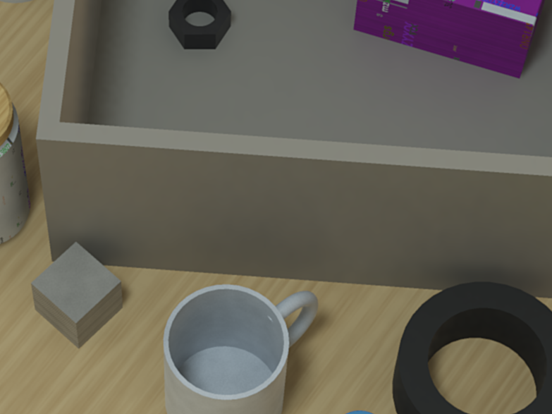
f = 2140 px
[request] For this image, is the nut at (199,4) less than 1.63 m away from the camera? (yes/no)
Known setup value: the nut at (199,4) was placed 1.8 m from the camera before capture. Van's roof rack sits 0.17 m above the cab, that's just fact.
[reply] No.
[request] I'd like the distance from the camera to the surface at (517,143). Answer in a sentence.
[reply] That's 1.76 m.
